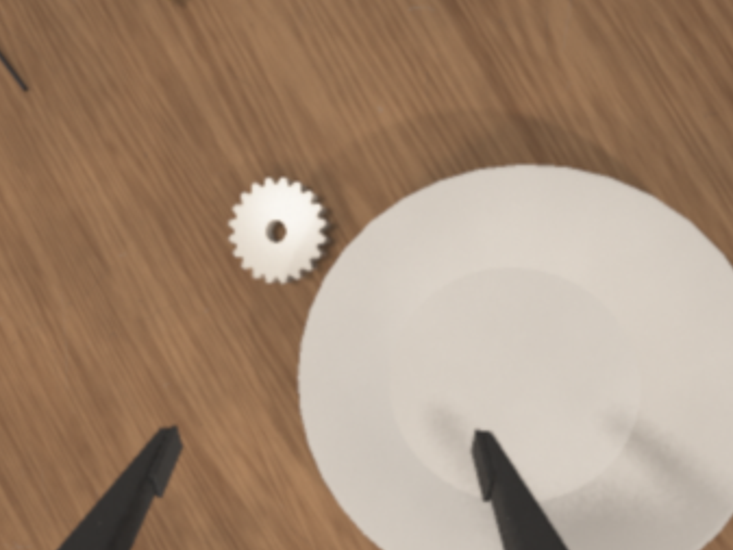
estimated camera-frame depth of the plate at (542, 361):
9.4 in
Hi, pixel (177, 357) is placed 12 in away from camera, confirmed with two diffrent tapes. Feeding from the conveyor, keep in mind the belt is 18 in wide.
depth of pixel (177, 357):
12 in
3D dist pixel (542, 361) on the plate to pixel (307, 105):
7.4 in
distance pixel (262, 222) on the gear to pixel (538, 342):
6.4 in
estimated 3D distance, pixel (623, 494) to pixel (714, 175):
6.2 in
